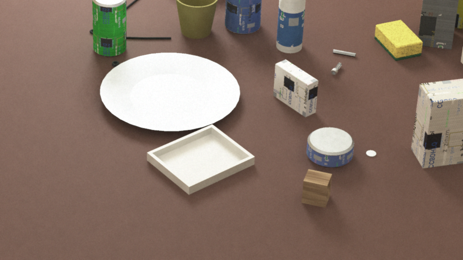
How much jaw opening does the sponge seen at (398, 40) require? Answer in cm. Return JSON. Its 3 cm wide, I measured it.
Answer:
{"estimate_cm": 3}
